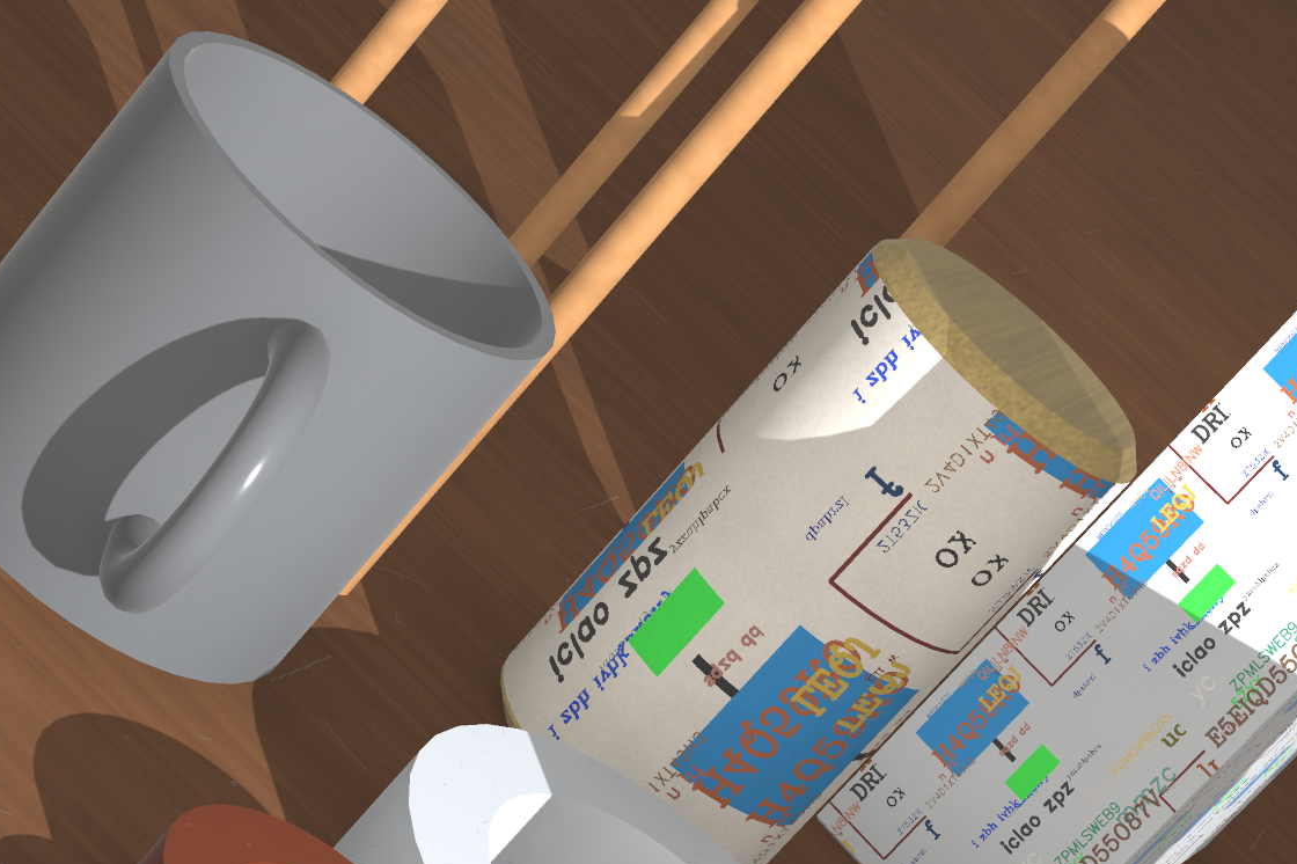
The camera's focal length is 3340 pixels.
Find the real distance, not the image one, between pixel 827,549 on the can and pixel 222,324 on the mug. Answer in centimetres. The Euclidean distance from pixel 827,549 on the can to pixel 222,324 on the mug measures 12.9cm.
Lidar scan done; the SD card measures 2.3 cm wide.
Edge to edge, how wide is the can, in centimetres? The can has a width of 6.5cm.
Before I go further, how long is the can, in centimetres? The true length of the can, not its pixel size, is 12cm.
